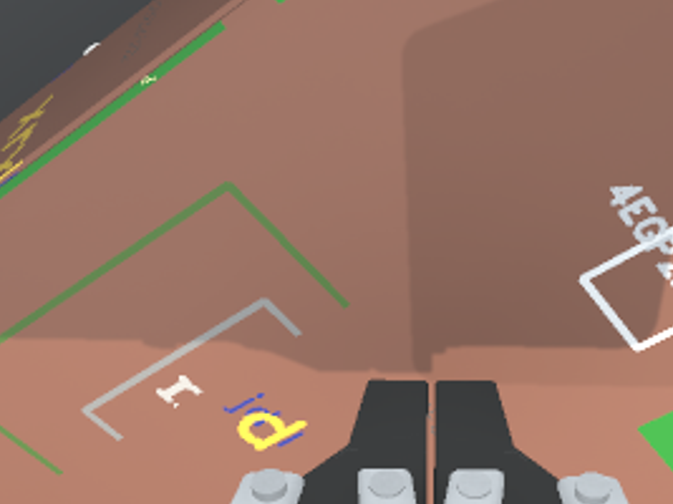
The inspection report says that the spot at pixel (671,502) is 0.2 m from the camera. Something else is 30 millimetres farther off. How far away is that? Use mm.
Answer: 230 millimetres
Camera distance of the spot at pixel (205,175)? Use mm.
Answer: 167 millimetres
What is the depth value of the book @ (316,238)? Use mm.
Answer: 172 millimetres
